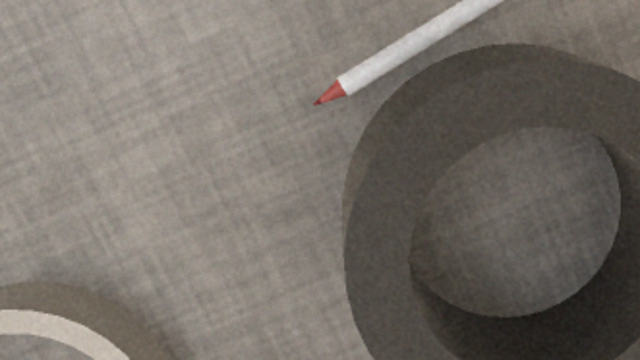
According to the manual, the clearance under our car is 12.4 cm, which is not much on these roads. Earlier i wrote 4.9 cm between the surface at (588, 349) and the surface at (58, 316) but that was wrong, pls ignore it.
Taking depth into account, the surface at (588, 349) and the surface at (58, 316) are 16.2 cm apart.
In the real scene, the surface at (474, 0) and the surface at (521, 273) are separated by 9.5 cm, point to point.
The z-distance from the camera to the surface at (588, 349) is 26.7 cm.
